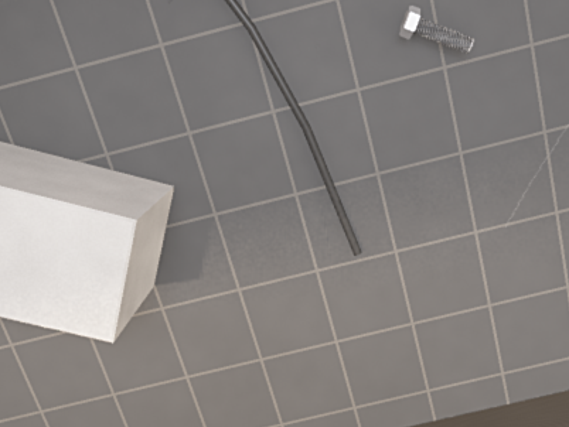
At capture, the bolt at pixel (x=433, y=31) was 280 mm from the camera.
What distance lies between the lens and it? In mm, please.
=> It's 280 mm away.
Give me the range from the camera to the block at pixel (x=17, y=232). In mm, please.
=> 253 mm.
